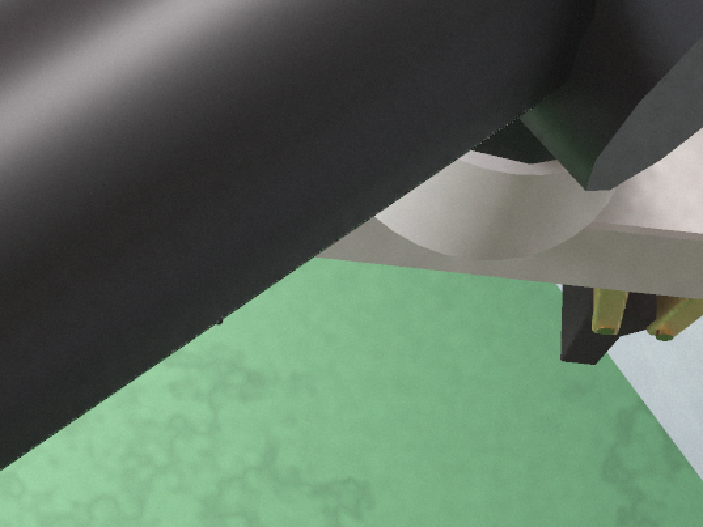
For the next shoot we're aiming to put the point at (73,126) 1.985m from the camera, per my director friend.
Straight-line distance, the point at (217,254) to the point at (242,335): 0.5m.
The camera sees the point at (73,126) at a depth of 0.605m.
